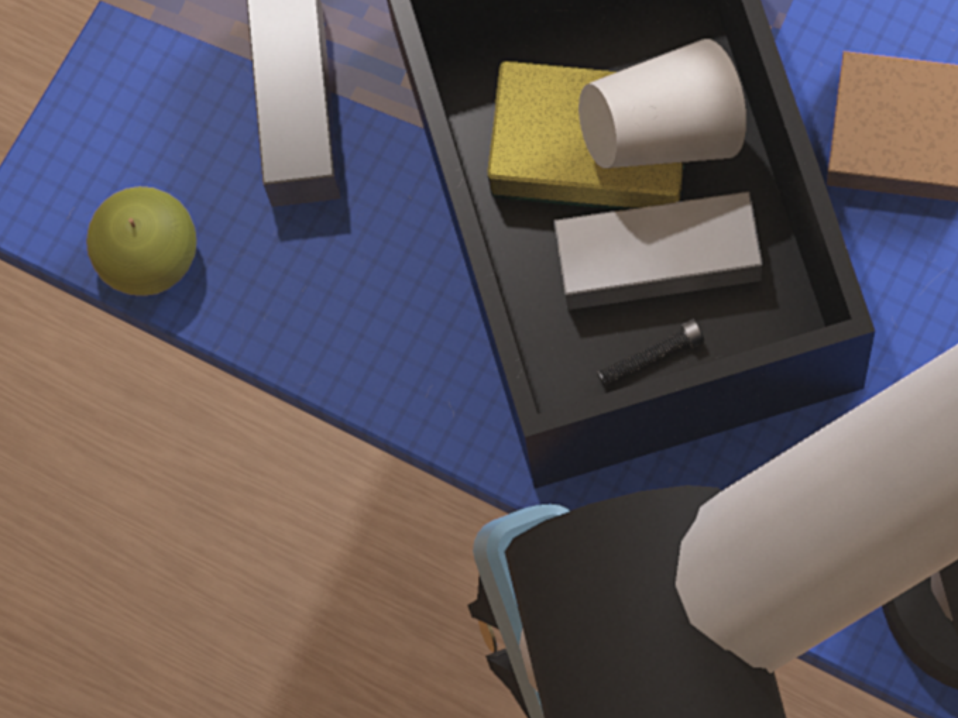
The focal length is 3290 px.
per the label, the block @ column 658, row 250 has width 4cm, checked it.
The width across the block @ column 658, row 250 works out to 4cm.
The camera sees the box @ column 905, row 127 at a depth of 150cm.
